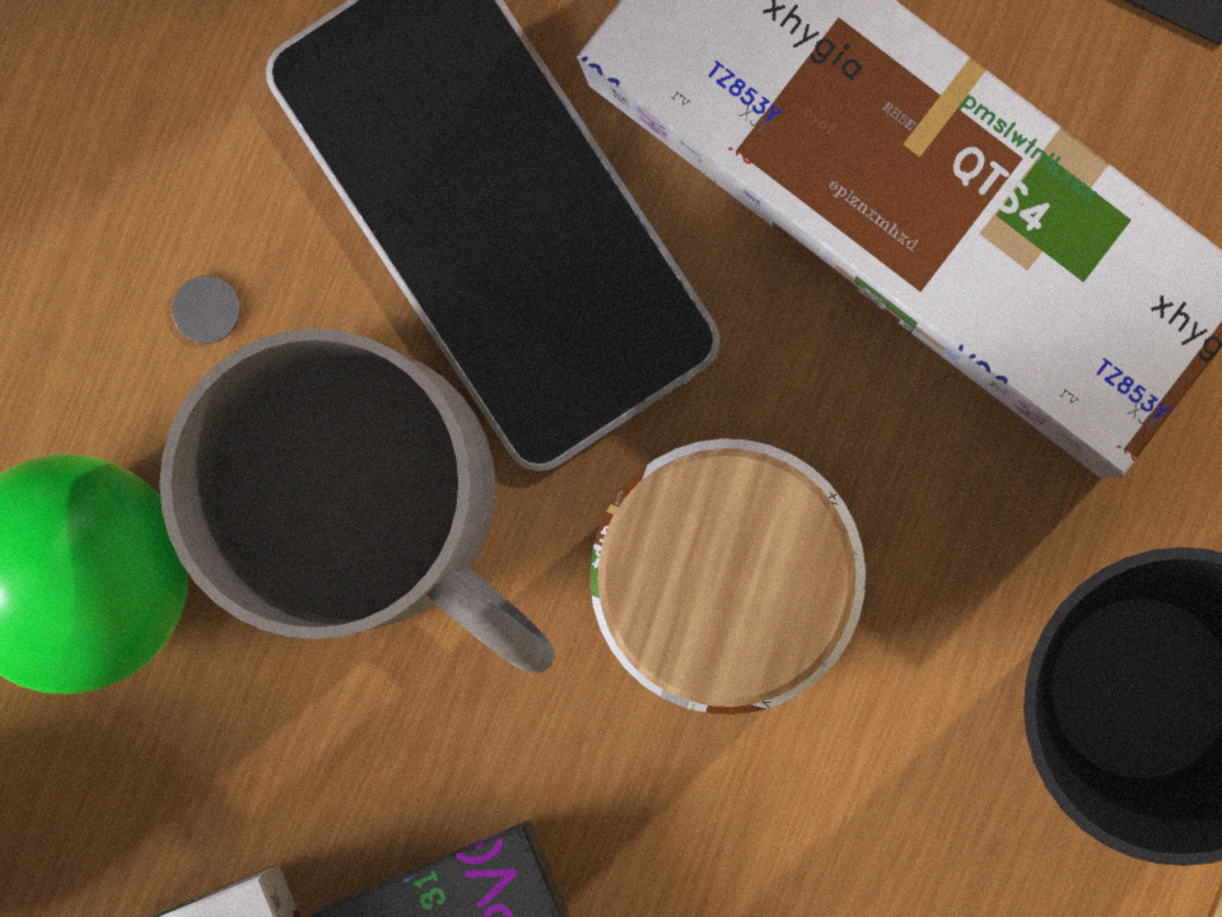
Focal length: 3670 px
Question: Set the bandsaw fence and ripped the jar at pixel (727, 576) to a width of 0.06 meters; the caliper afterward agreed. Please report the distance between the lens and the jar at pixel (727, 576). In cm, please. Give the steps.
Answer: True size = 6.0 cm (given)
Opposite edges: (591, 576), (864, 576)
Size in pixels = 864 − 591 = 273 px
Distance from the camera = focal length × true size ÷ size in pixels = 3670 × 6.0 ÷ 273 = 80.7 cm
